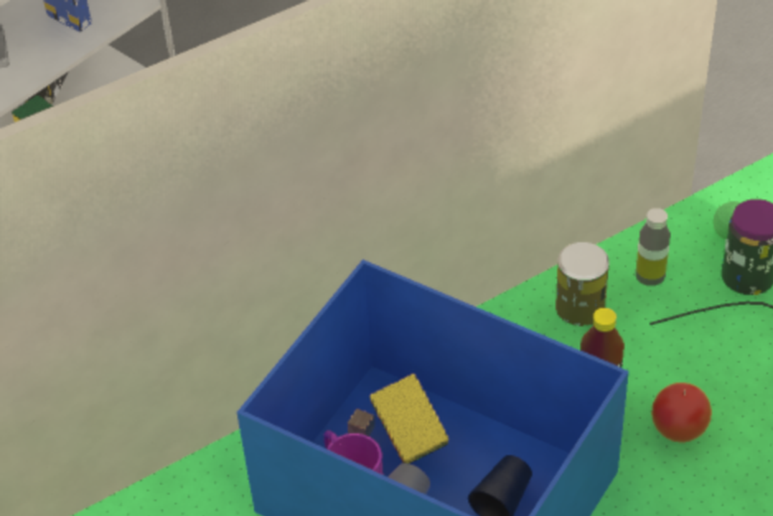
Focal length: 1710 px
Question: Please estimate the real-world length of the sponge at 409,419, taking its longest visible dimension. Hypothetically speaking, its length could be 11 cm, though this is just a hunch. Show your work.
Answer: Distance from the camera ≈ 229.7 cm
Edges: (390, 384), (427, 454)
Size in the image = √((427 − 390)² + (454 − 384)²) = 79 px
Actual size = distance from the camera × size in the image / focal length = 229.7 × 79 / 1710 = 10.6 cm
